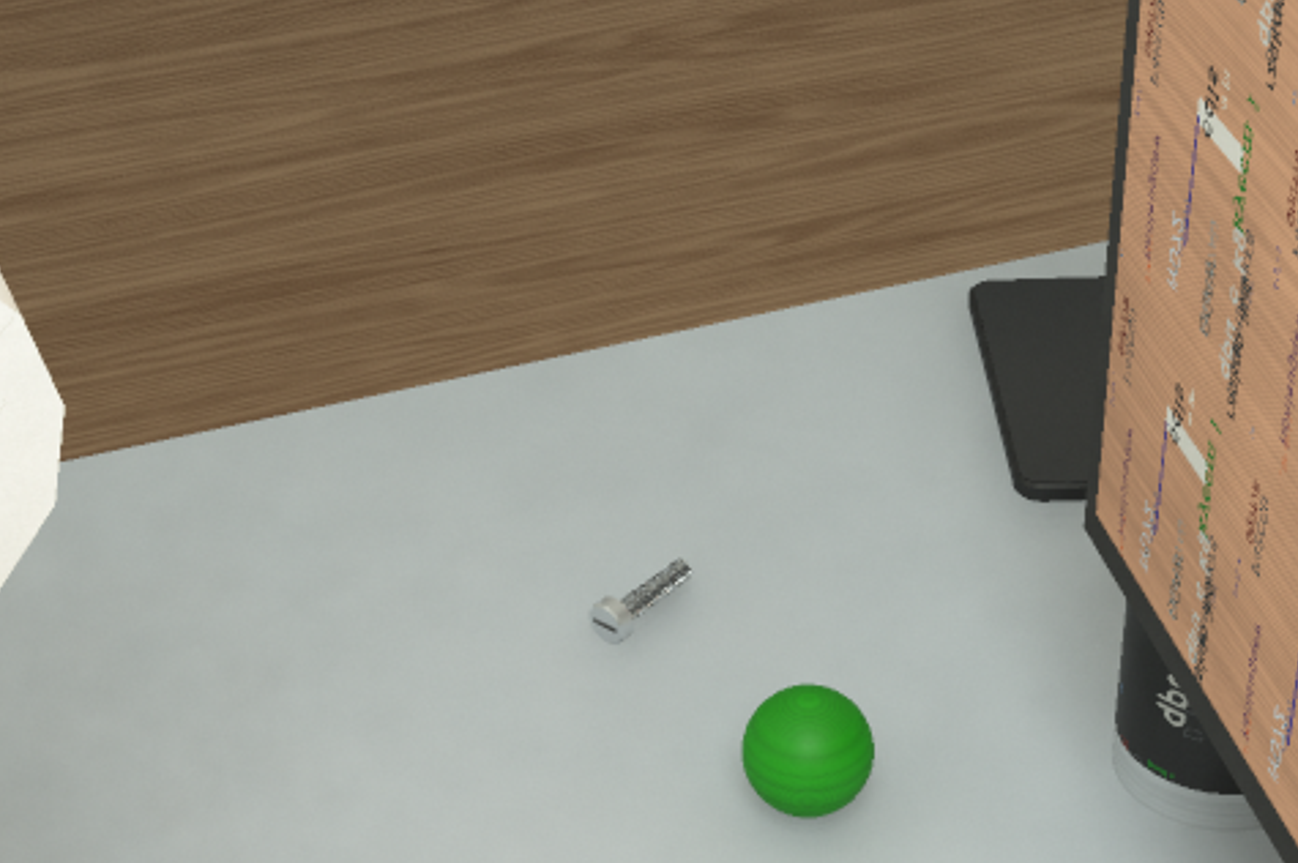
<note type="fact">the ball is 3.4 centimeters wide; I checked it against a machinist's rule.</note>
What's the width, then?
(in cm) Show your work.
Physical size = 3.4 cm (your figure)
There's nothing to calculate: the width is 3.4 cm.
